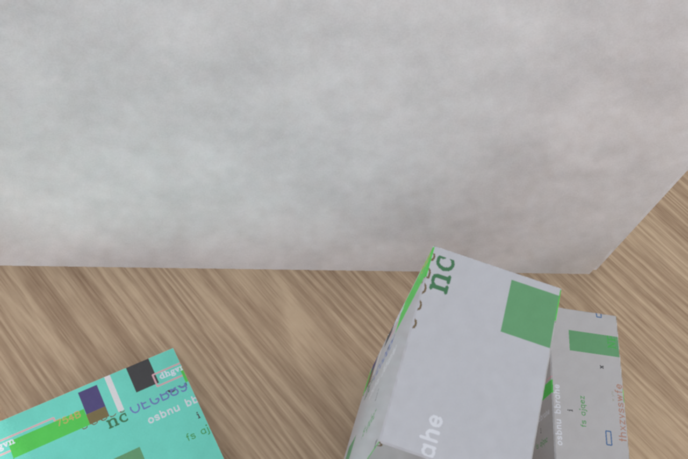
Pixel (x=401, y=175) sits 45.9 cm from the camera.
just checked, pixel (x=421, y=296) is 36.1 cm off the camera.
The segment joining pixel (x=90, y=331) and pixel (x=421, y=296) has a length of 25 cm.
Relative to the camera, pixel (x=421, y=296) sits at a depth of 36.1 cm.
